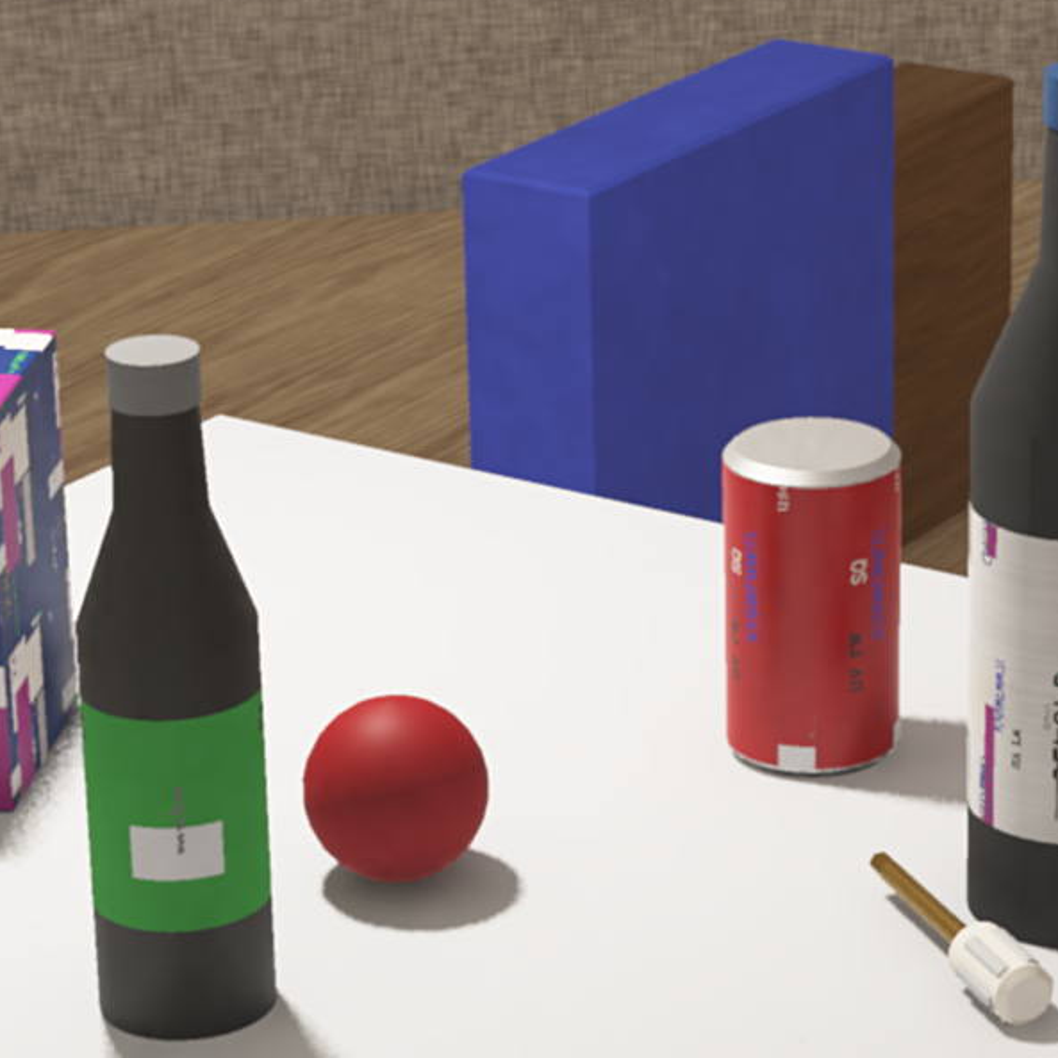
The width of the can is 0.06 m.
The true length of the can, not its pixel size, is 0.13 m.
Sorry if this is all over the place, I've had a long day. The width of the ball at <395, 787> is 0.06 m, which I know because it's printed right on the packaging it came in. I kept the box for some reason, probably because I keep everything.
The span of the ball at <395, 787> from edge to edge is 0.06 m.
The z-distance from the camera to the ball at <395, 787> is 1.44 m.
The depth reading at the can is 1.52 m.
